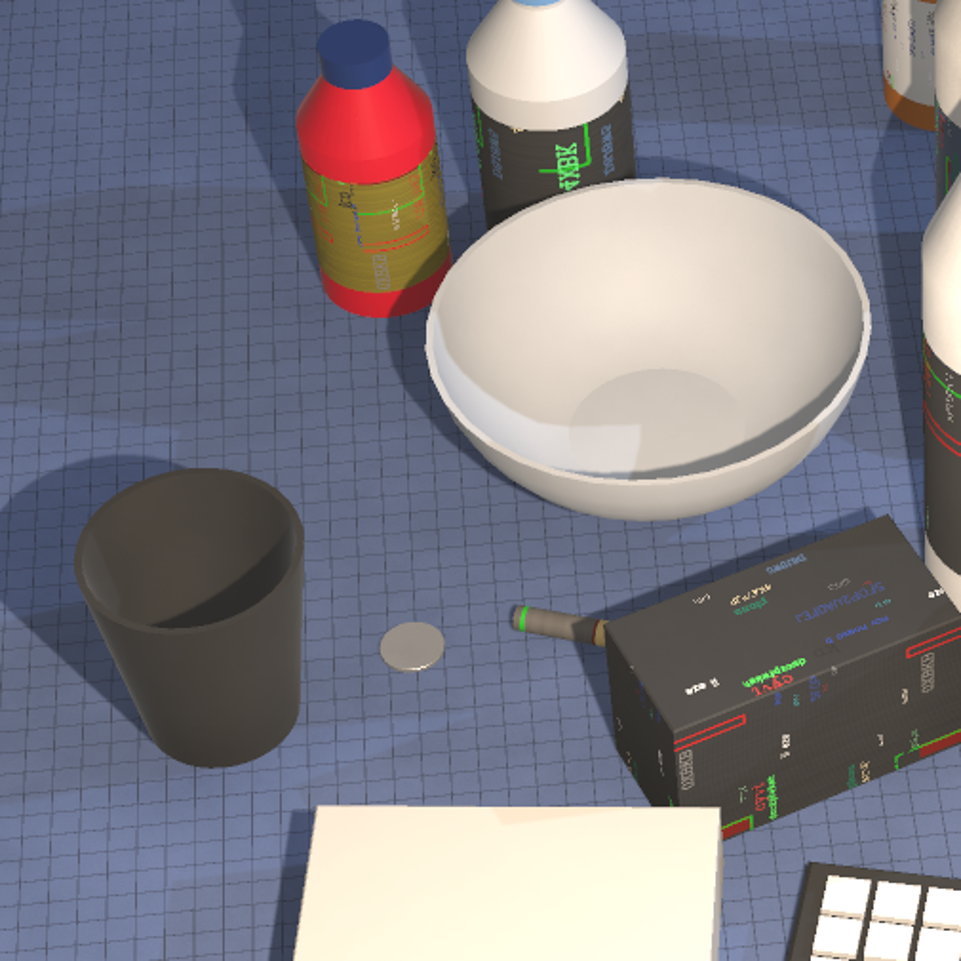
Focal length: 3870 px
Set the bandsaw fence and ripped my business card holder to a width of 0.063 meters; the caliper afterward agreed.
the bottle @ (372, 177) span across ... 0.06 meters.
